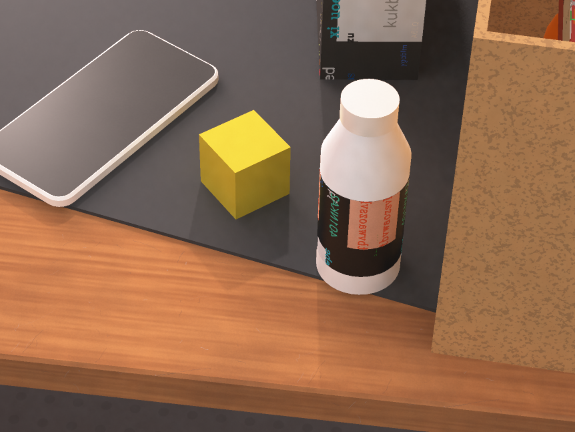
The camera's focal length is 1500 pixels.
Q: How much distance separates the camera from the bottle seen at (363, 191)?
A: 77.9 cm.
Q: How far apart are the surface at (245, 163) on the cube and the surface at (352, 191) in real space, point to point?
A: 9.5 cm.
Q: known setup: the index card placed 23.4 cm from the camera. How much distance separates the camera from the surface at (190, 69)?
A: 95.6 cm.
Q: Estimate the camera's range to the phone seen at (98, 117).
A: 92.3 cm.
